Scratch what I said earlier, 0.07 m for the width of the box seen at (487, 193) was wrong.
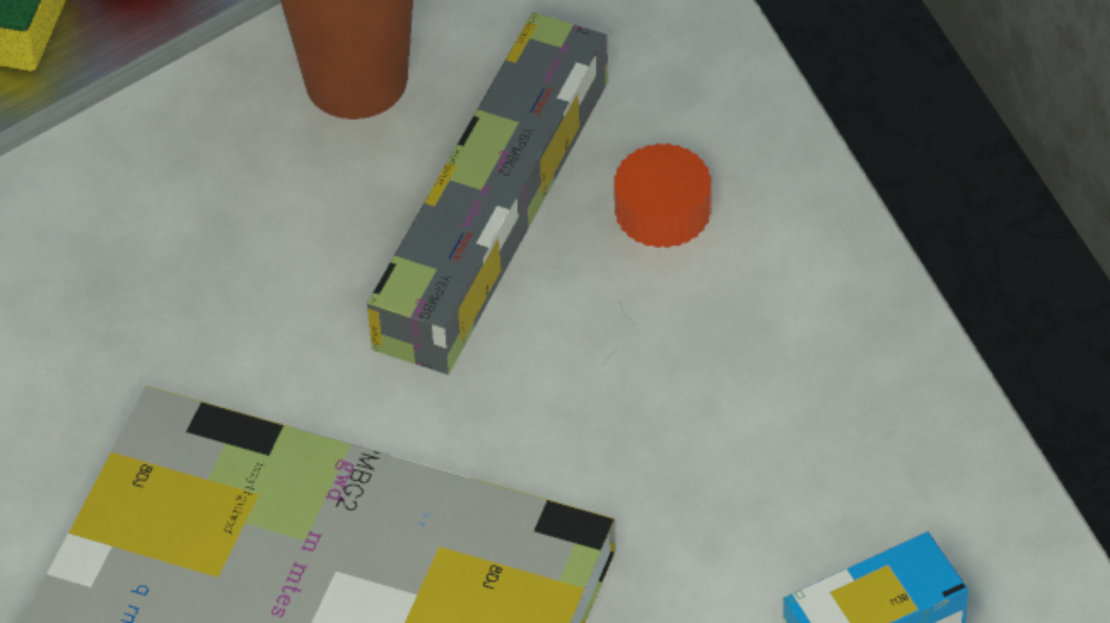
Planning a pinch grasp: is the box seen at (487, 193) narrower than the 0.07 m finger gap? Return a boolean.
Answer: True
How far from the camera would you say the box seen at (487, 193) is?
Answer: Approx. 1.99 m
